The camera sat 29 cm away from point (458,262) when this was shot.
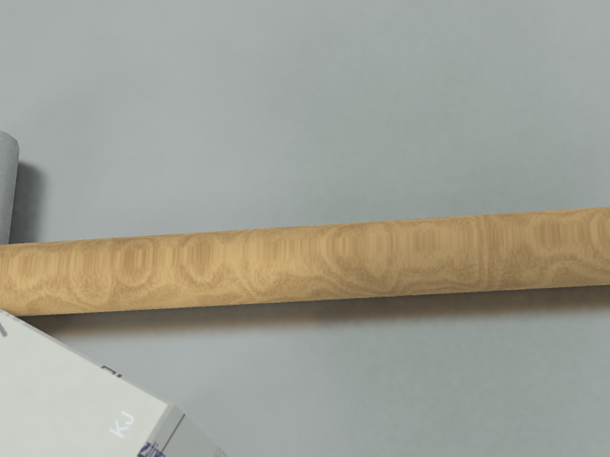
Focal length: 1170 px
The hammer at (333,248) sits 30 cm from the camera.
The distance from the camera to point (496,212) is 31 cm.
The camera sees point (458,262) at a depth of 29 cm.
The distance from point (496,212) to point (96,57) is 13 cm.
